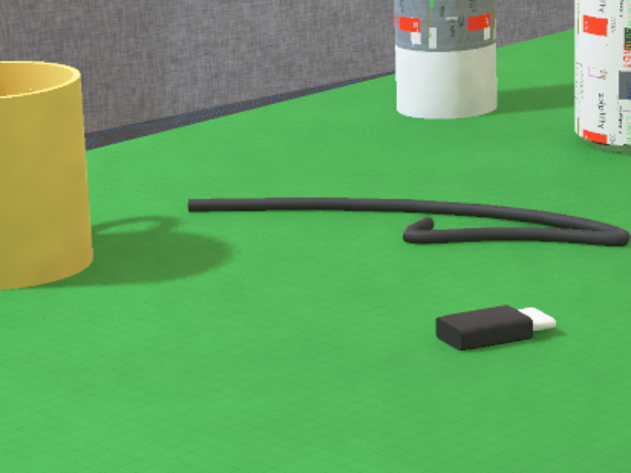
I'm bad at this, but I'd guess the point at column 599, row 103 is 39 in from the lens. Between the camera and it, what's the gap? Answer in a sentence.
The camera is separated from the point at column 599, row 103 by 50 in.

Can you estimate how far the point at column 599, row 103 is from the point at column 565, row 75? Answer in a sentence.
Measured point to point, the point at column 565, row 75 and the point at column 599, row 103 are 8 in apart.

